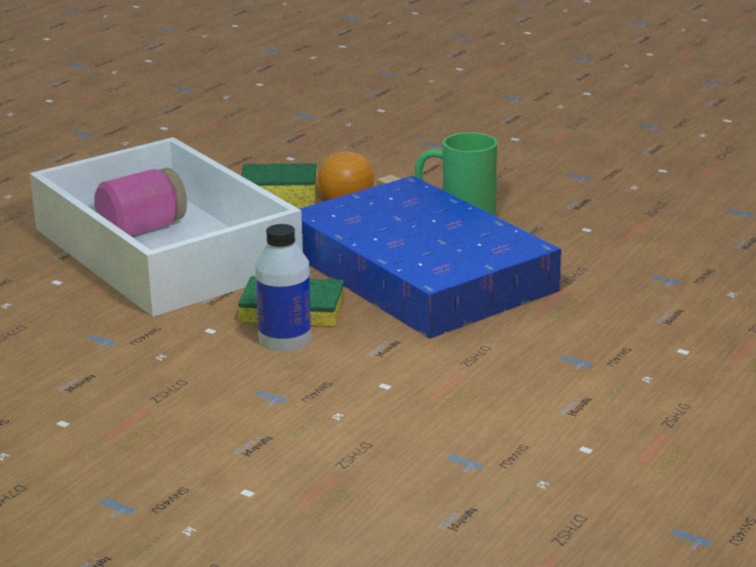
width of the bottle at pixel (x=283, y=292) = 0.06 m.
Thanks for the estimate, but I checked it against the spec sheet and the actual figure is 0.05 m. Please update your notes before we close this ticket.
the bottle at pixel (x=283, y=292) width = 0.05 m.
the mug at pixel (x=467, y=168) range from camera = 1.75 m.
